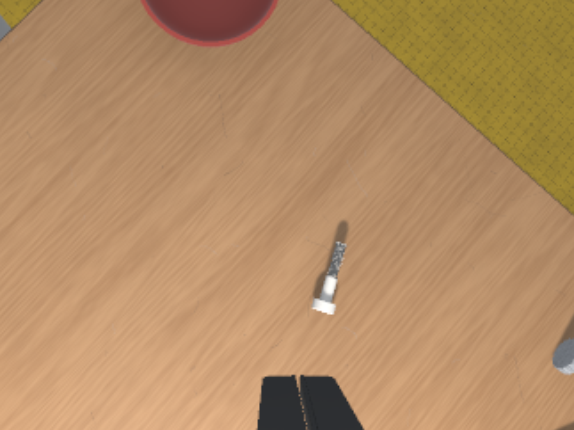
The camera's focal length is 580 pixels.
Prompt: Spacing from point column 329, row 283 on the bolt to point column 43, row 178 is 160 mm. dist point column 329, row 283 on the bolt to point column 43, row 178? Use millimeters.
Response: 160

